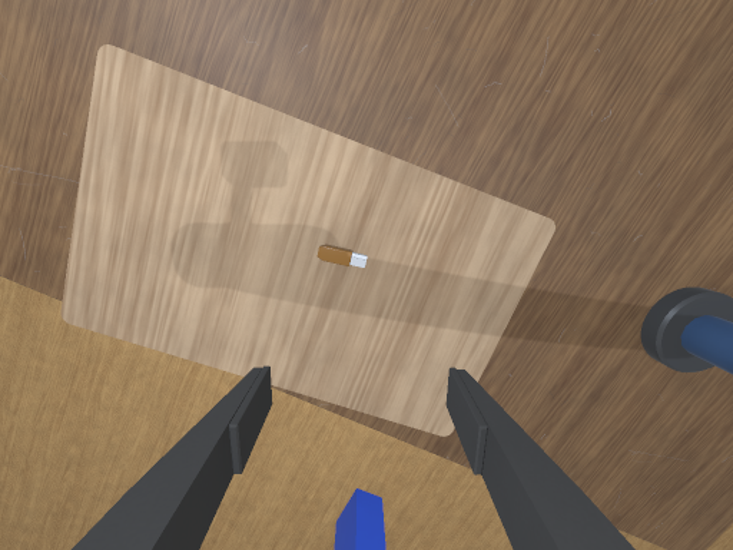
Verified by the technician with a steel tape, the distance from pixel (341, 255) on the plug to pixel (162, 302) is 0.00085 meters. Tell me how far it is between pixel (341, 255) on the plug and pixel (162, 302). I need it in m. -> 0.00085 meters can't be right. It looks like about 0.192 meters.
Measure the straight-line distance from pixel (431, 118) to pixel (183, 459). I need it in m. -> ~0.3 meters
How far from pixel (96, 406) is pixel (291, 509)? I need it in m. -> ~0.992 meters
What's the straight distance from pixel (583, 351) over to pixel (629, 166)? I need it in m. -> ~0.193 meters
